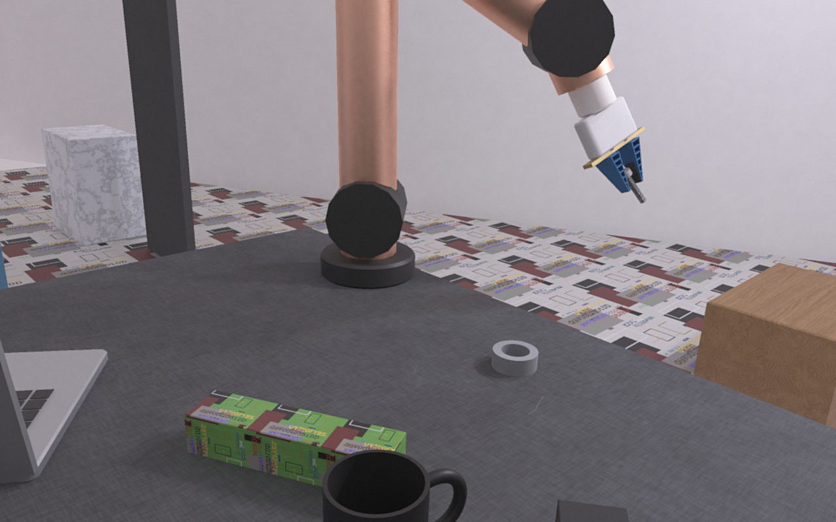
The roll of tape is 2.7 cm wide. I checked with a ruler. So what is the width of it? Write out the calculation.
Real span = 2.7 cm (your figure)
There's nothing to calculate: the width is 2.7 cm.
